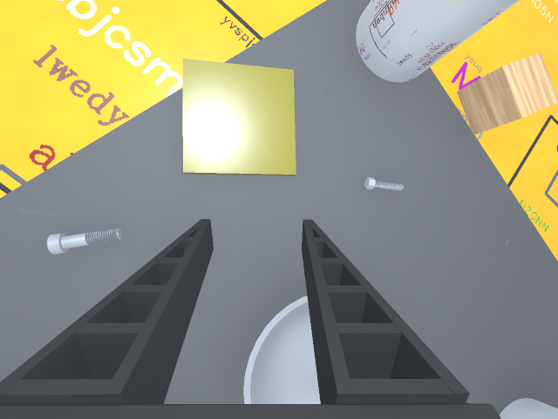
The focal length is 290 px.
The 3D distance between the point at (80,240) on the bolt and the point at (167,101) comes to 3 inches.
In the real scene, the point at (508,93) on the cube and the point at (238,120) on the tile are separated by 6 inches, point to point.
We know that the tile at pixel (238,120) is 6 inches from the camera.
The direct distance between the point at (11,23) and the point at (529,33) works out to 13 inches.
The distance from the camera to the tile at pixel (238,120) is 6 inches.
